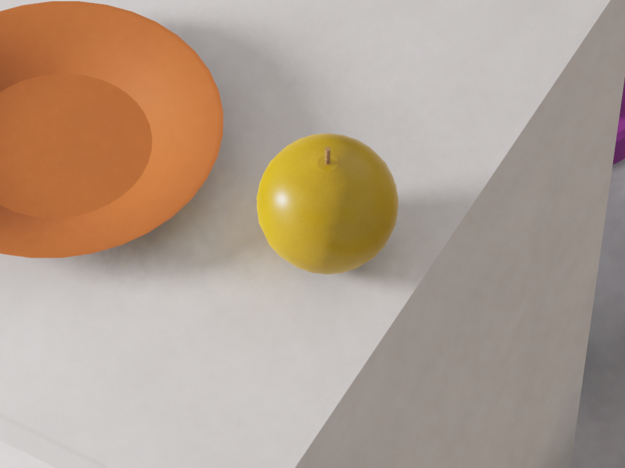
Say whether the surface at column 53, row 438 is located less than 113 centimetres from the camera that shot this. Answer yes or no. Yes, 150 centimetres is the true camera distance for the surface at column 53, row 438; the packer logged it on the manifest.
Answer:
no
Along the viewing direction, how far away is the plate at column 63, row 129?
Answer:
about 163 centimetres
